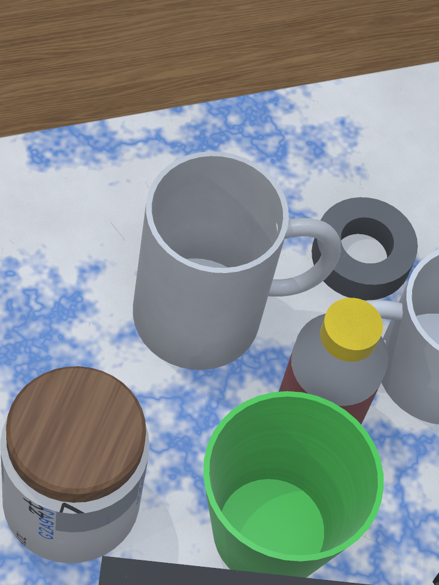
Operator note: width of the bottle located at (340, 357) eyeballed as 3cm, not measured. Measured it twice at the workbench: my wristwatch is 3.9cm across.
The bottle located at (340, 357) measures 5cm across.
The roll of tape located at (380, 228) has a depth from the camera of 90cm.
